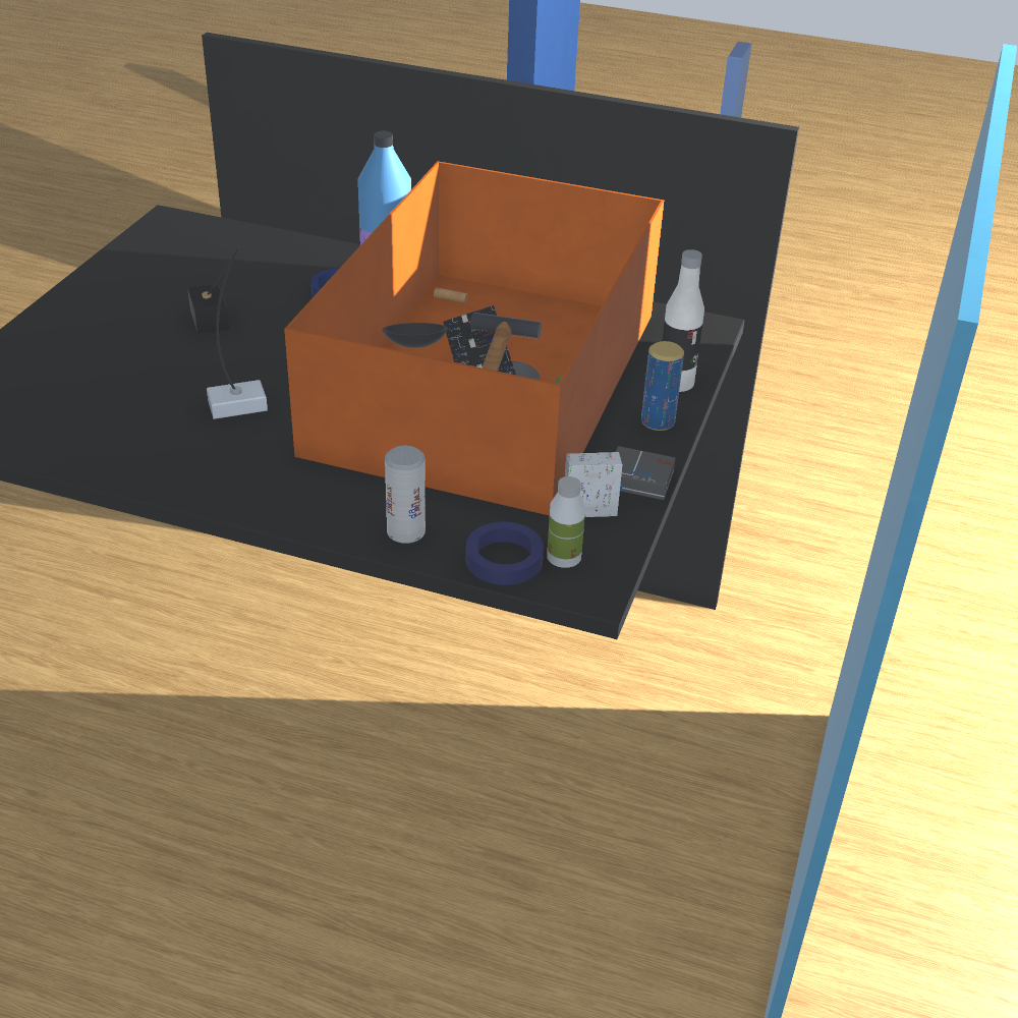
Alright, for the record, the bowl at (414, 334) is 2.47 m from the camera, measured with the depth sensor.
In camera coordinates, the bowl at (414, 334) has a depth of 2.47 m.
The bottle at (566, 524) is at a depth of 2 m.
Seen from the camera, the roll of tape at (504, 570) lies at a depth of 2 m.
